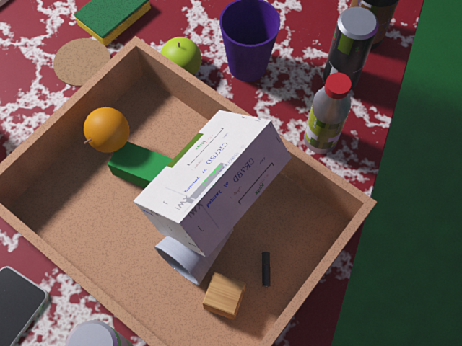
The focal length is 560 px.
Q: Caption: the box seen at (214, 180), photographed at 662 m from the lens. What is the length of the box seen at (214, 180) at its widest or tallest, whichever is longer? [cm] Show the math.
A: 662 m can't be right, so I'll go by the picture.
Depth ≈ 66.2 cm
Opposite edges: (164, 235), (270, 120)
Size in pixels = √((270 - 164)² + (235 - 120)²) = 156 px
Physical size = depth × size in pixels / focal length = 66.2 × 156 / 560 = 18.4 cm
